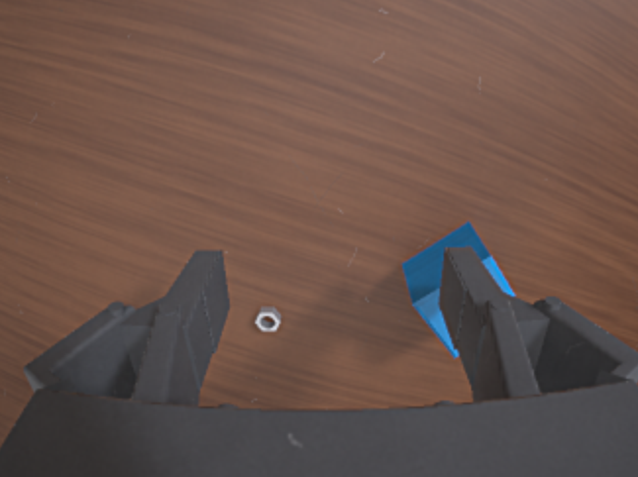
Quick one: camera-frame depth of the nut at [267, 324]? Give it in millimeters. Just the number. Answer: 203
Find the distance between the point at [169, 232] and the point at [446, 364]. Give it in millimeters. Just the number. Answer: 142
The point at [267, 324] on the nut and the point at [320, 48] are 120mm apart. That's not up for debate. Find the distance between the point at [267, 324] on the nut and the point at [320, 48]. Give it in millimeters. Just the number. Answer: 120
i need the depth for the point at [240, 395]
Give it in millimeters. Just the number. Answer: 229
